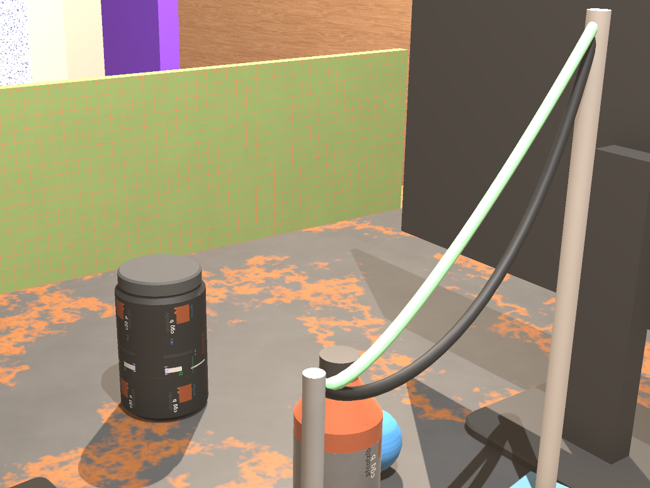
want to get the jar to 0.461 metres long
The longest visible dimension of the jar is 0.157 metres.
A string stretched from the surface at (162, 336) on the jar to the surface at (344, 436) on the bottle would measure 0.256 metres.
